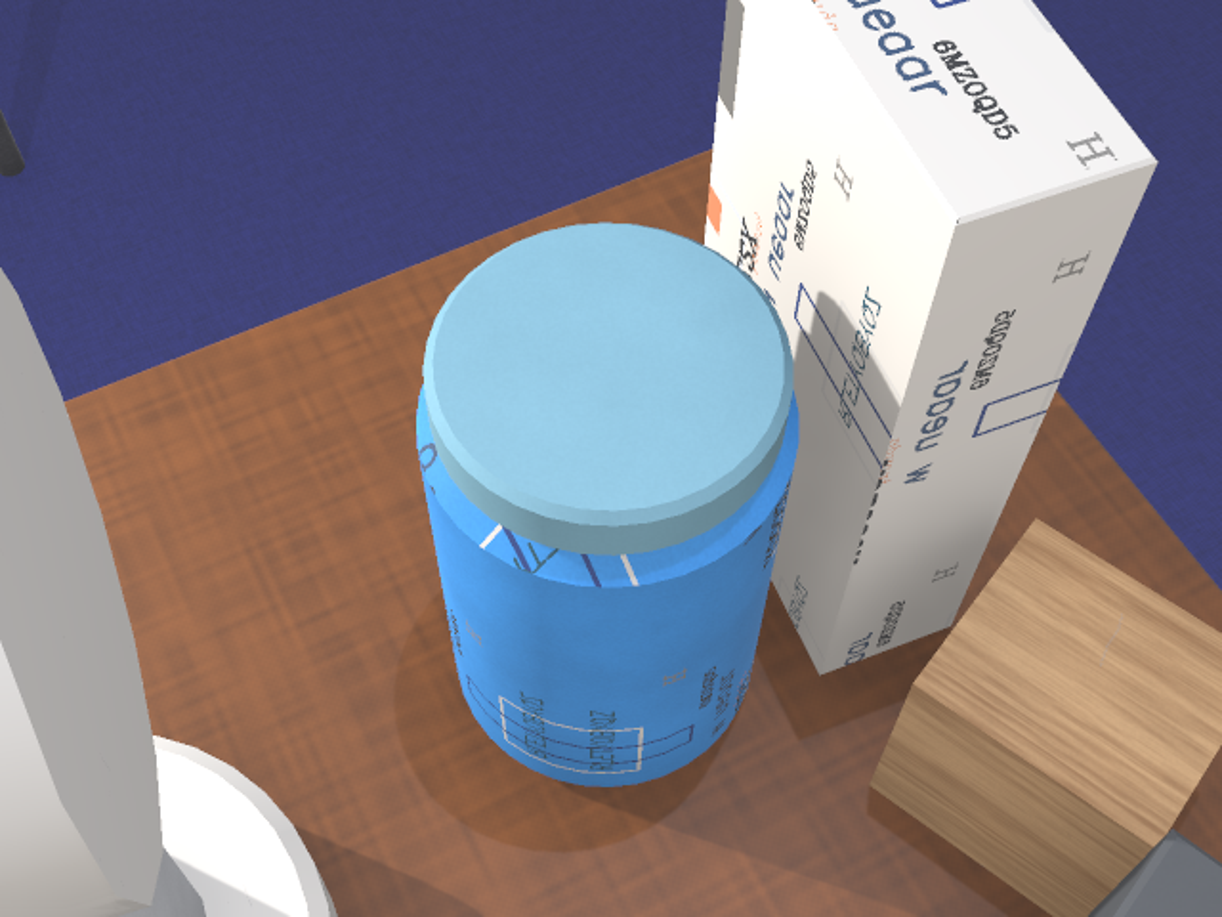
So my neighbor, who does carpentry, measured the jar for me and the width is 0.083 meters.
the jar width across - 0.083 meters
